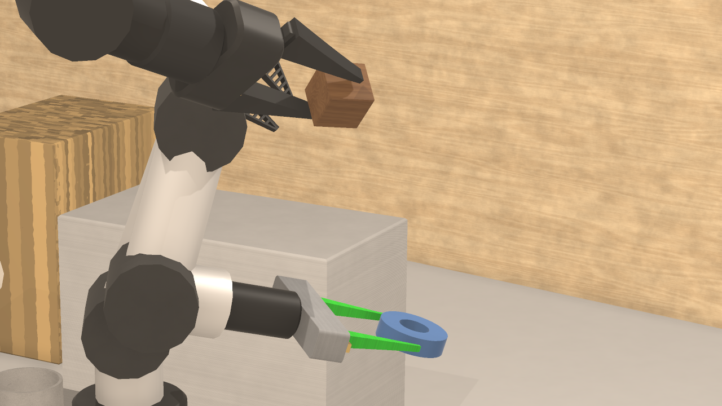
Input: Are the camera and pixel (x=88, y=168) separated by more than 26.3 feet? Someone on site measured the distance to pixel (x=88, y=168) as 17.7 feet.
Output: No.
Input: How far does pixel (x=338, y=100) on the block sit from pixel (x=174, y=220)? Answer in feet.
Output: 0.9
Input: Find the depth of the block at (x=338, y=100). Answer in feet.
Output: 6.6
